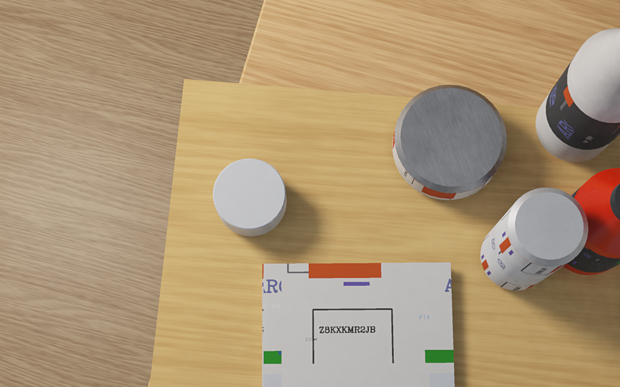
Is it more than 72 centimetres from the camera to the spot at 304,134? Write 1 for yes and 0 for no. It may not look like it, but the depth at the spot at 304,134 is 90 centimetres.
1.

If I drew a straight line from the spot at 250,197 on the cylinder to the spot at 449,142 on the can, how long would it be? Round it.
Approx. 15 centimetres.

